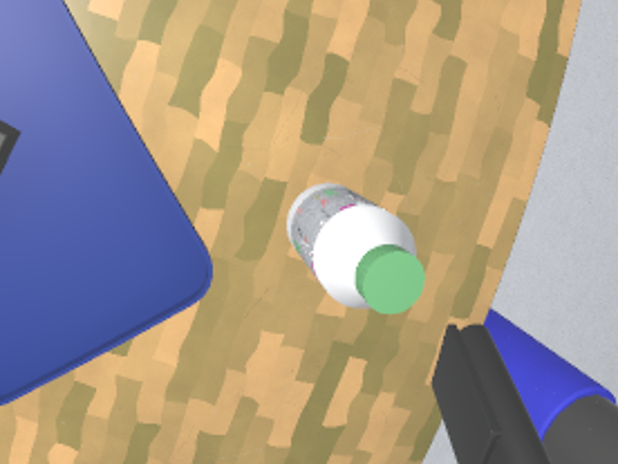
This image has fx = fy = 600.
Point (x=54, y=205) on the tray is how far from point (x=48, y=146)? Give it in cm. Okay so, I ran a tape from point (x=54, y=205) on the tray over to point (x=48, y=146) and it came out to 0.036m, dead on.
3.6 centimeters, going by the figure you gave.

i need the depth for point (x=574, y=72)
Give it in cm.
126 centimeters from the camera.

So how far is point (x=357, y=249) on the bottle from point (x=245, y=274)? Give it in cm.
Straight line: 12 centimeters.

